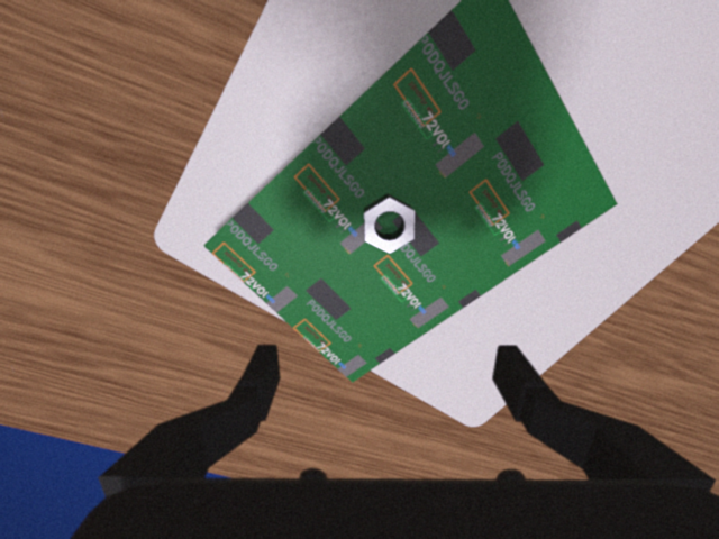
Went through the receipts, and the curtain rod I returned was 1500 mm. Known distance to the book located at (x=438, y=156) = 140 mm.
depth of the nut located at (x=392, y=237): 147 mm.
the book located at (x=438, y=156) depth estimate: 140 mm.
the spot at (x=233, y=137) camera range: 151 mm.
